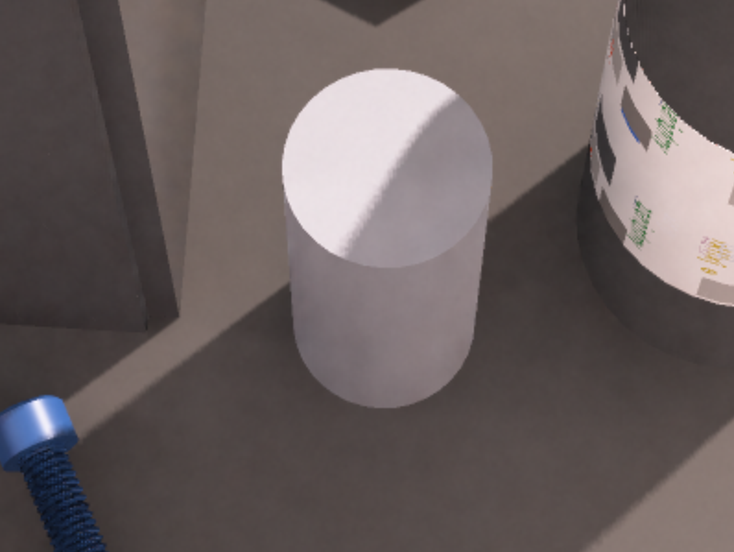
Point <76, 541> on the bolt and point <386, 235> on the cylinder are 0.103 m apart.
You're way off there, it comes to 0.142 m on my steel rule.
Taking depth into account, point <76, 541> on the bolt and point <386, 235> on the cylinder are 0.142 m apart.
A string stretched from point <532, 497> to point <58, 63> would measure 0.23 m.
